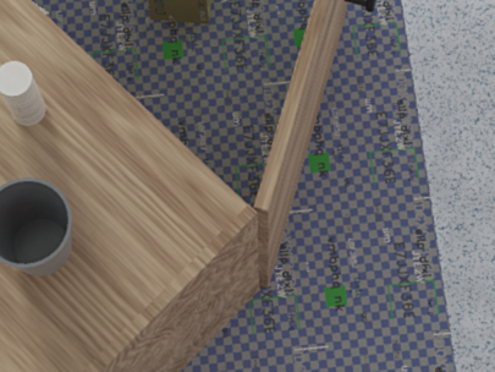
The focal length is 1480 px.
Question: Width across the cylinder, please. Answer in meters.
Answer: About 0.03 m across.

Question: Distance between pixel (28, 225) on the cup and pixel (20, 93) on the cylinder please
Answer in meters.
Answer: Approximately 0.13 m.

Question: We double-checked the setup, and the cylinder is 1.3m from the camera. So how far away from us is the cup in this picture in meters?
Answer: 1.35 m.

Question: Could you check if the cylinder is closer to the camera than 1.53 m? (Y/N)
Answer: Y

